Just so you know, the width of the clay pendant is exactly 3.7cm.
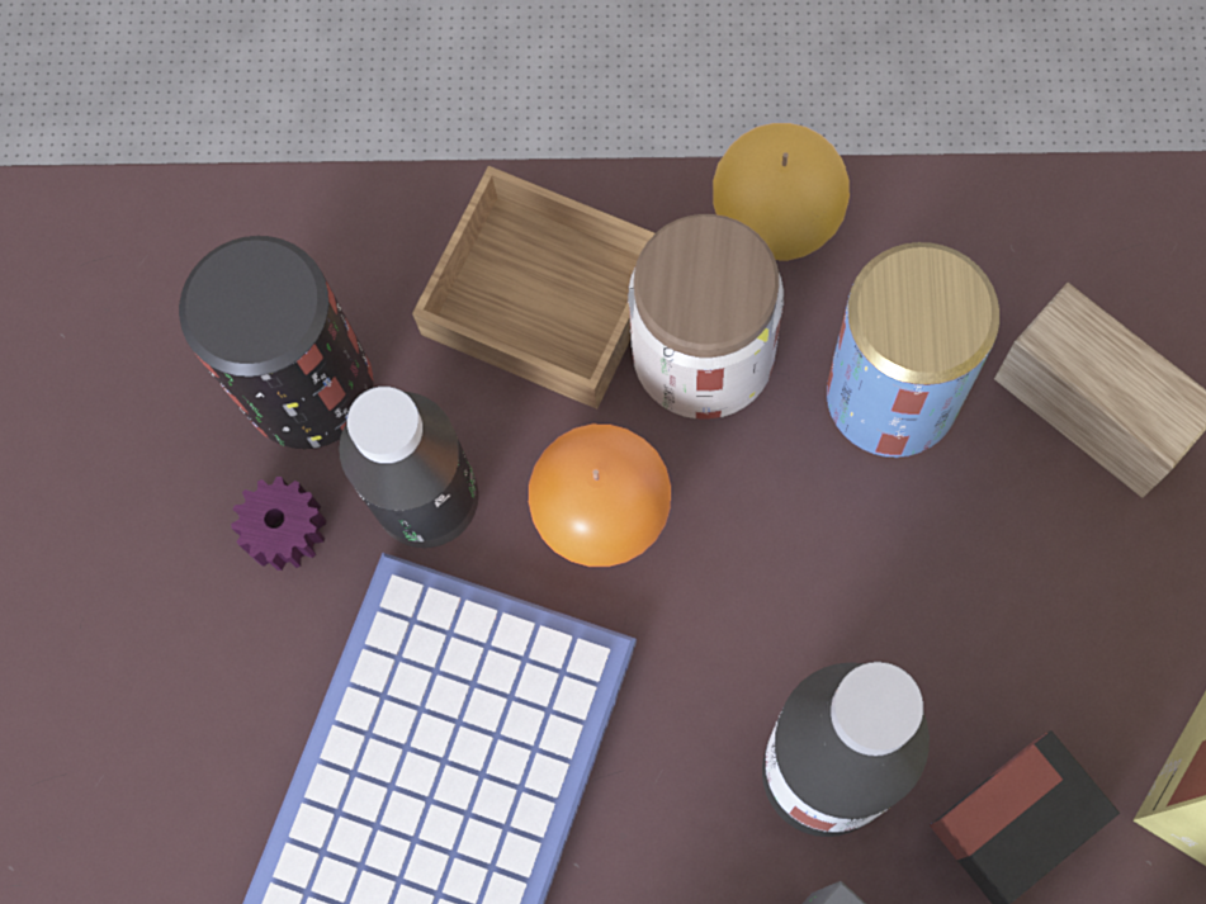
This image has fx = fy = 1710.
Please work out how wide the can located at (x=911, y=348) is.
6.3cm, roughly.

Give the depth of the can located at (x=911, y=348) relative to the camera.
Roughly 73.7cm from the viewpoint.

